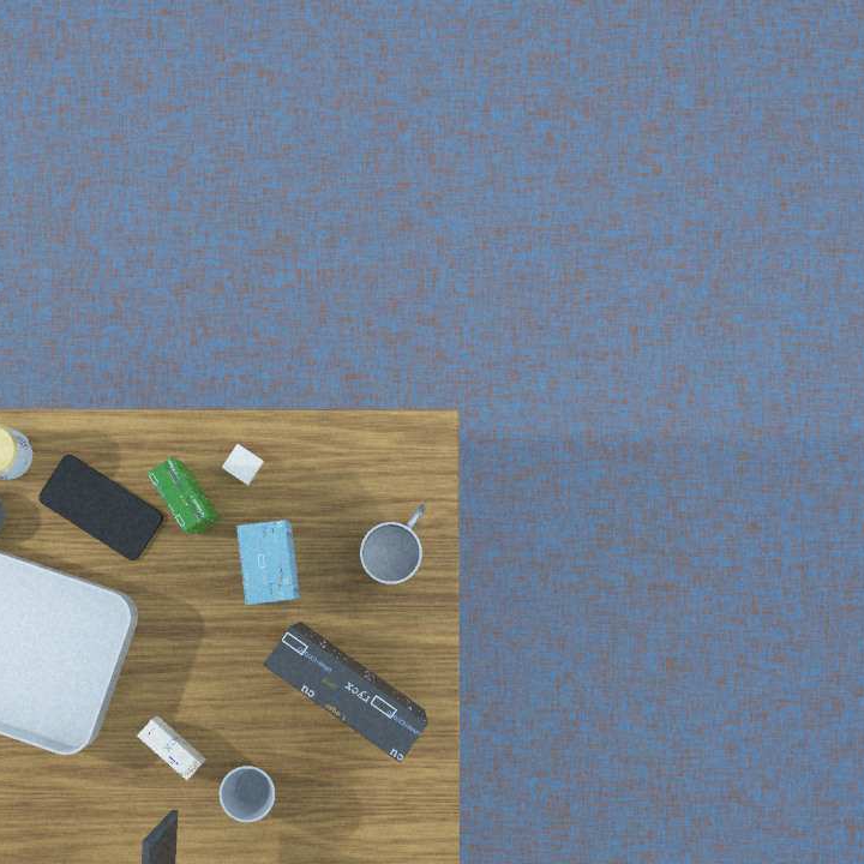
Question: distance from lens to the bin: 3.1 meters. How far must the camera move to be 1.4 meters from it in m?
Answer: 1.7

